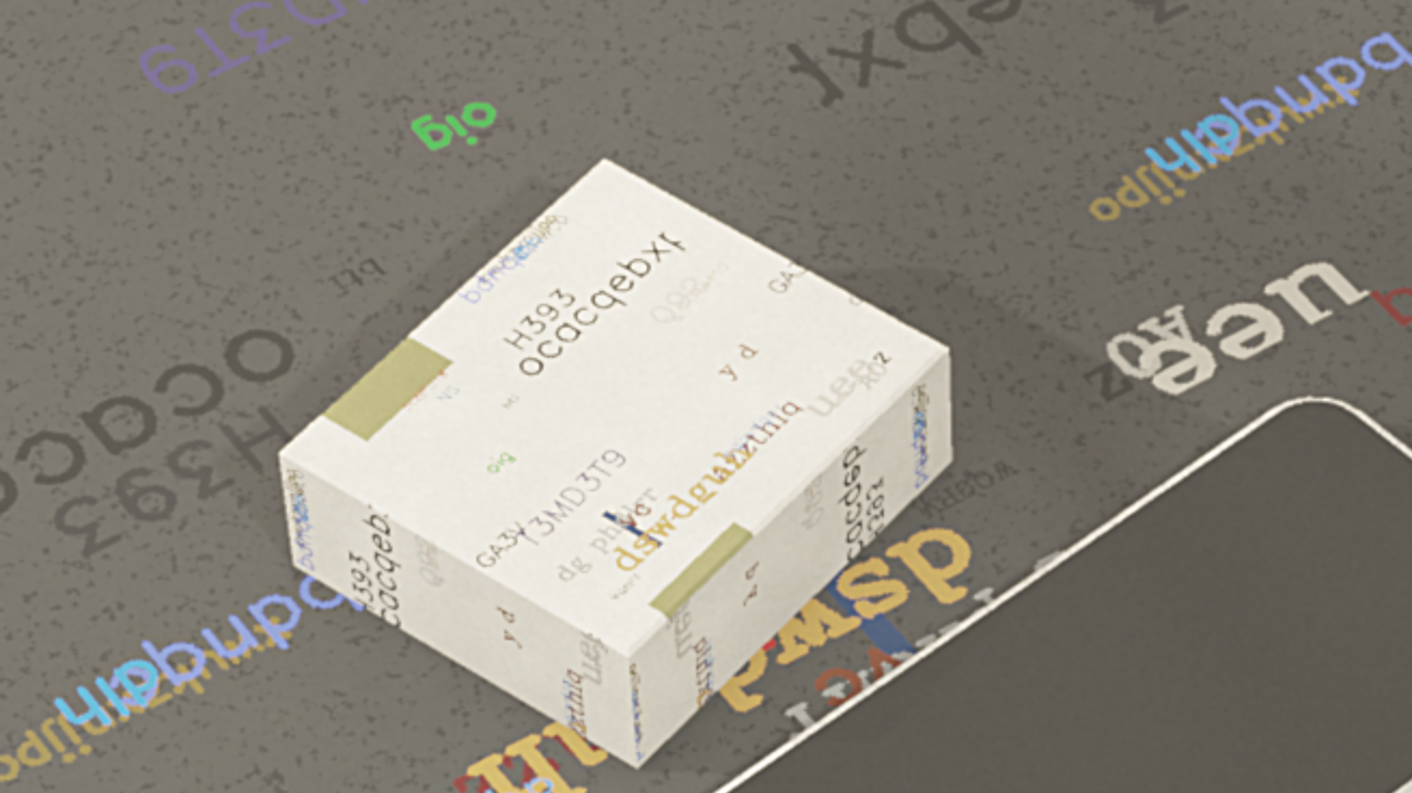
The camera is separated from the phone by 113.7 cm.
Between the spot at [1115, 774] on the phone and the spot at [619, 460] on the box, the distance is 9.6 cm.
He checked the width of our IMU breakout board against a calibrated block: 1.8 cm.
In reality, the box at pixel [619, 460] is 8.8 cm wide.
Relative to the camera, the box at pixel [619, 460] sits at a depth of 115.2 cm.
